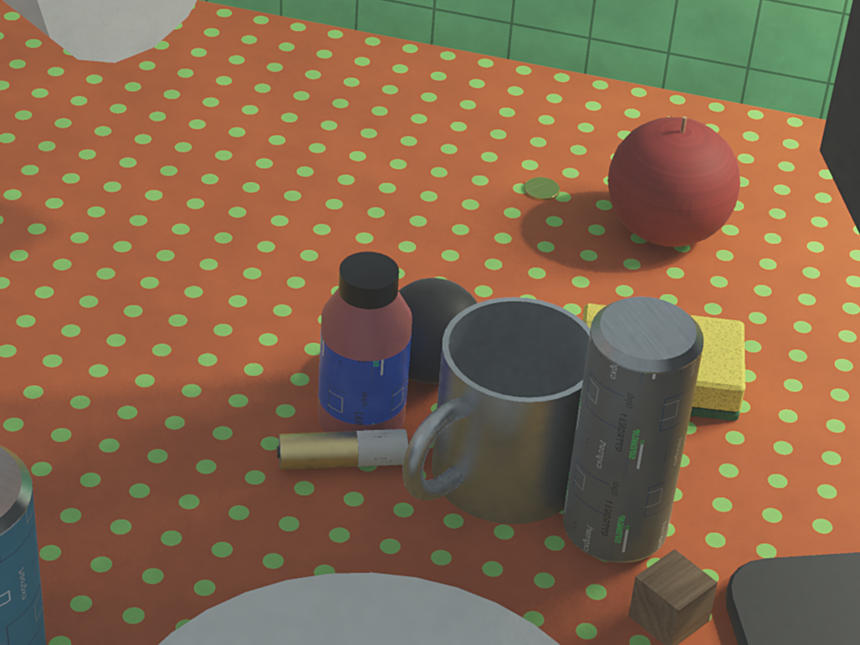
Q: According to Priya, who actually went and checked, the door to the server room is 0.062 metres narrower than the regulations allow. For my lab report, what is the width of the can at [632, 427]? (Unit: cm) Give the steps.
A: Distance ≈ 95.7 cm
Edge pixels: (577, 421), (685, 437)
Size in the image = √((685 - 577)² + (437 - 421)²) = 109 px
Focal length ≈ 2020 px
True size = distance · size in the image / focal length = 95.7 · 109 / 2020 = 5.2 cm
